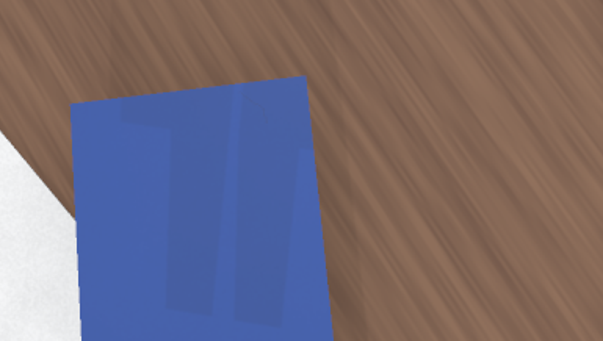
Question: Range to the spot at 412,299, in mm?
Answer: Roughly 148 mm

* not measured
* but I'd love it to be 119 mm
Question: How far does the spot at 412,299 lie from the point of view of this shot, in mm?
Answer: Roughly 148 mm

